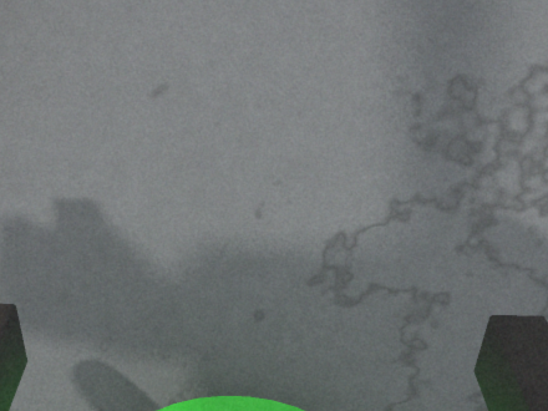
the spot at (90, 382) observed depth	18.4 cm.
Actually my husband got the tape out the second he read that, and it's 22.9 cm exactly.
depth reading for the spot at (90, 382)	22.9 cm.
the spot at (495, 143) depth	18.4 cm.
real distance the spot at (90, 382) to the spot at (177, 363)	3.2 cm.
